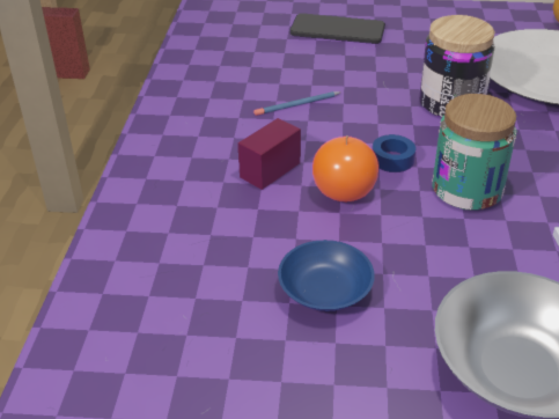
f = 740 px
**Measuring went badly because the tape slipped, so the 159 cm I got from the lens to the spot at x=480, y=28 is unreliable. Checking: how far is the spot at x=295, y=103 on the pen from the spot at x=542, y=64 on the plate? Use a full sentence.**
The distance from the spot at x=295, y=103 on the pen to the spot at x=542, y=64 on the plate is 37 cm.

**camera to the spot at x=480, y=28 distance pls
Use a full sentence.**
The distance from the camera to the spot at x=480, y=28 is 90 cm.

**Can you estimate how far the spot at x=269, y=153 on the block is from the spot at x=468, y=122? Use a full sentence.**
The Euclidean distance from the spot at x=269, y=153 on the block to the spot at x=468, y=122 measures 22 cm.

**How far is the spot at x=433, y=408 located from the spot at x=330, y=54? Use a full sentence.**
The vector from the spot at x=433, y=408 to the spot at x=330, y=54 has a length of 61 cm.

